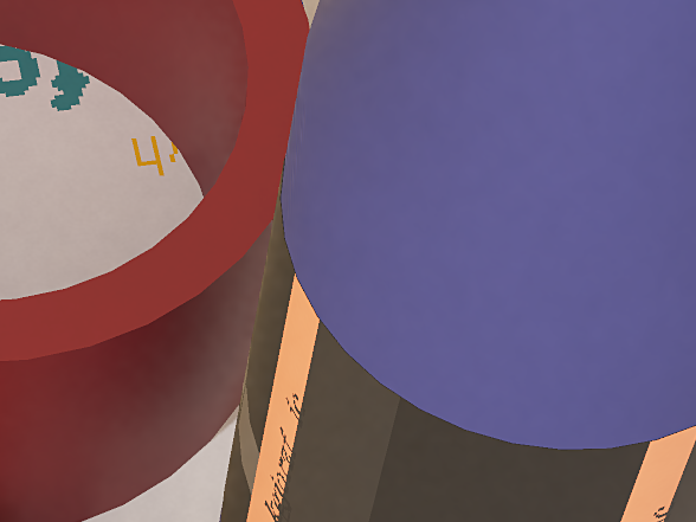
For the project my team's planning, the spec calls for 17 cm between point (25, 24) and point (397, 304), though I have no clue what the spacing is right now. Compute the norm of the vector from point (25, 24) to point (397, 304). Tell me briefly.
About 18 cm apart.
